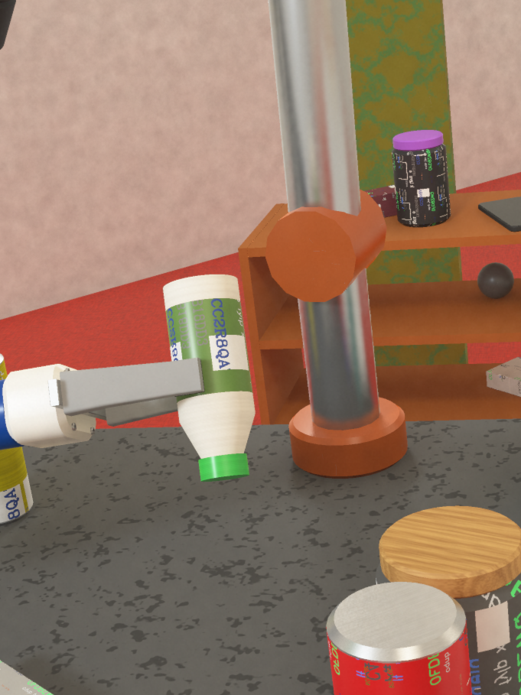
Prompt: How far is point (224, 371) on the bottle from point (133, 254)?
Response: 360.5 cm.

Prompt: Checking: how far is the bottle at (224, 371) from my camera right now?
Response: 78.8 cm.

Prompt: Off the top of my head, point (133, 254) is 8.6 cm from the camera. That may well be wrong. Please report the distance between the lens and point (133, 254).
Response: 435.6 cm.

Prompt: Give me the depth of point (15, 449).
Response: 101.8 cm.

